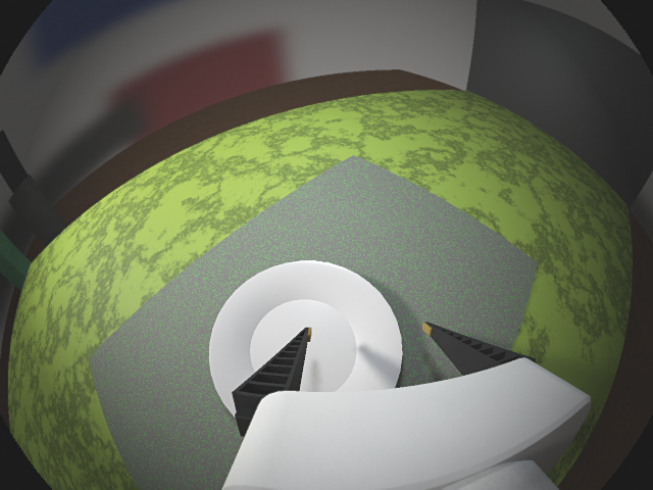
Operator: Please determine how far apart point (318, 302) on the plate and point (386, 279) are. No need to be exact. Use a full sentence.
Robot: The direct distance between point (318, 302) on the plate and point (386, 279) works out to 7cm.
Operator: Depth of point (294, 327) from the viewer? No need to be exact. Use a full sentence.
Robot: The camera is separated from point (294, 327) by 19cm.
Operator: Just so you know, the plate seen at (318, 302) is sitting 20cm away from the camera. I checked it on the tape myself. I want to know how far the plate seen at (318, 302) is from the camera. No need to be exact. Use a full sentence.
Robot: The plate seen at (318, 302) sits 20cm from the camera.
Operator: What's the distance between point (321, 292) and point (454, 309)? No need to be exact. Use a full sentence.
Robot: Point (321, 292) and point (454, 309) are 13cm apart.
